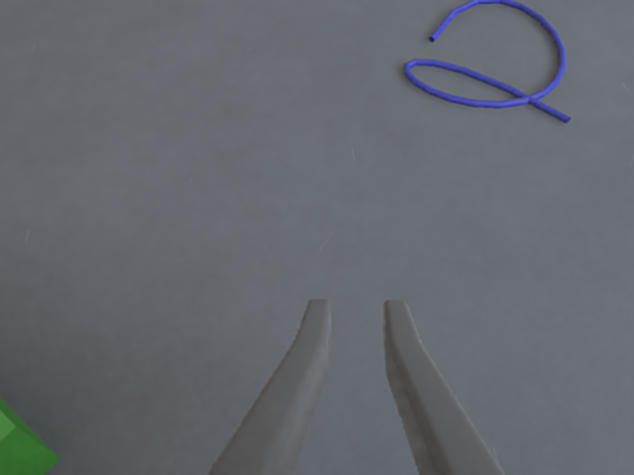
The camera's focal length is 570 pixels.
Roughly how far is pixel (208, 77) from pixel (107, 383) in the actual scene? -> 182 mm
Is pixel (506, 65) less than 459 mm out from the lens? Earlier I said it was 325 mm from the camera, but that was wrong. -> yes
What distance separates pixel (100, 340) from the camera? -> 226 mm
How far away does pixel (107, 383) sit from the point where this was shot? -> 215 mm
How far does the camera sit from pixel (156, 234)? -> 257 mm
